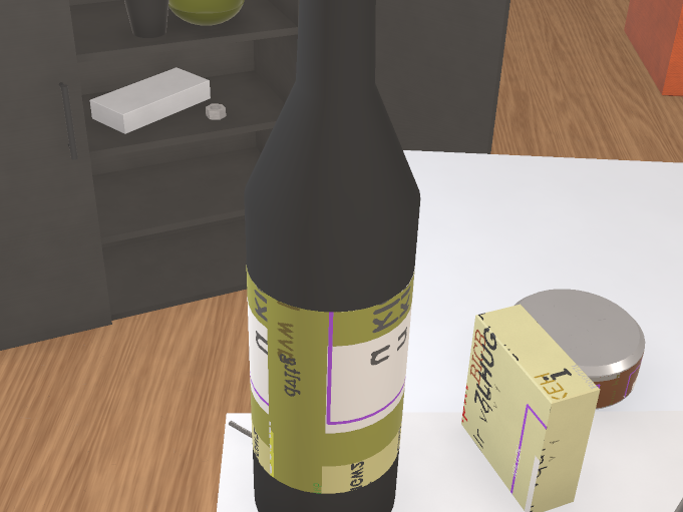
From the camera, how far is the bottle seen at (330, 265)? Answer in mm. about 382 millimeters
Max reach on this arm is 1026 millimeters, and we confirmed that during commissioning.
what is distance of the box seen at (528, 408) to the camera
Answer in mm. about 475 millimeters
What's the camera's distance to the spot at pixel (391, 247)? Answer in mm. about 389 millimeters
